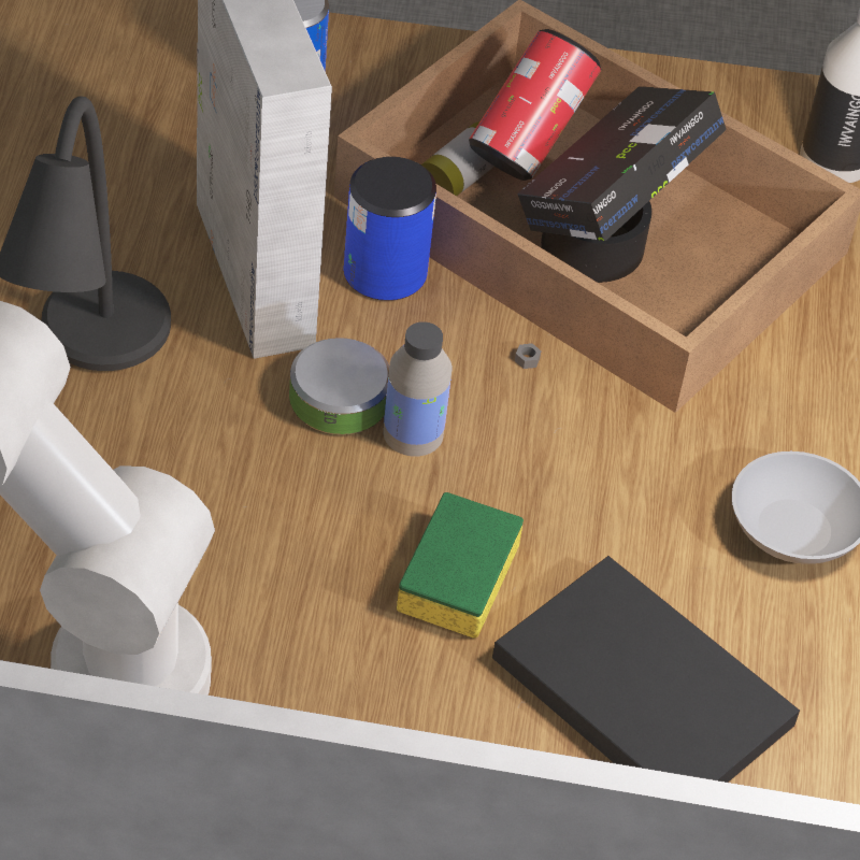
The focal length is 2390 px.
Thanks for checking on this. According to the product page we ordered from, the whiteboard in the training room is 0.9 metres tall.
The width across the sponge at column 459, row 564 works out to 0.07 metres.
